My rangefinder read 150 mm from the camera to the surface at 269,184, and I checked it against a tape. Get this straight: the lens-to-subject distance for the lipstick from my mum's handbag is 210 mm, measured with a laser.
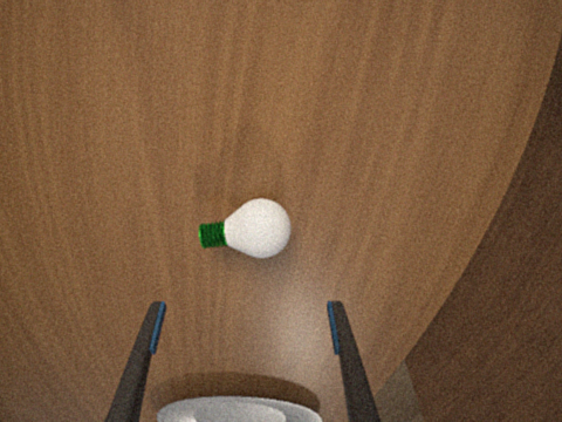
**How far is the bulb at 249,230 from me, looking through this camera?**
The bulb at 249,230 is at a depth of 134 mm.

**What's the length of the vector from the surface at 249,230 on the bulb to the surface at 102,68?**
The segment joining the surface at 249,230 on the bulb and the surface at 102,68 has a length of 93 mm.

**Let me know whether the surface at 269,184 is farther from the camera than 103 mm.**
yep

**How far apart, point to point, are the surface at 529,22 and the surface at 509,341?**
The vector from the surface at 529,22 to the surface at 509,341 has a length of 503 mm.

